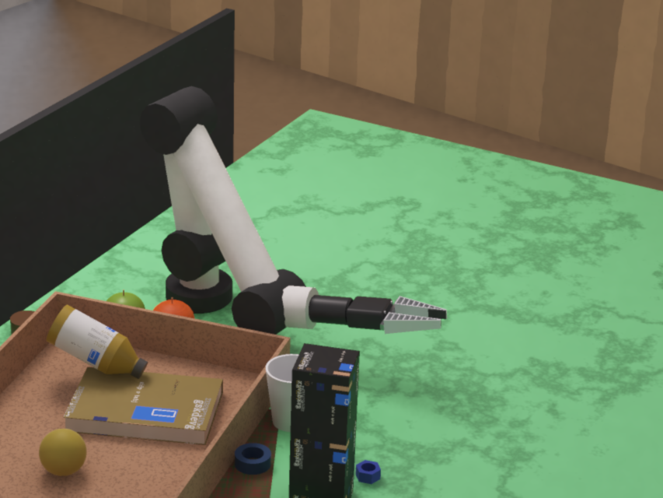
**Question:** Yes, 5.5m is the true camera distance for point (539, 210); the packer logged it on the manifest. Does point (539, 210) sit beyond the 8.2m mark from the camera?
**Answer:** nope

